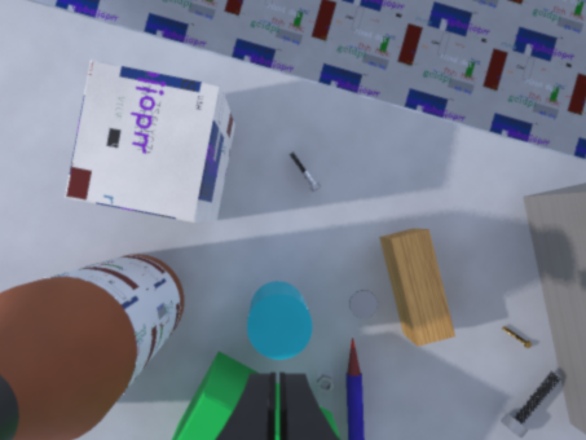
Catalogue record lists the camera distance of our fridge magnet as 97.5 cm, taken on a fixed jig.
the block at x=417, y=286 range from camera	27.6 cm
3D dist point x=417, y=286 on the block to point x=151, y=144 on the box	17.3 cm
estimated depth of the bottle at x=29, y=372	13.6 cm
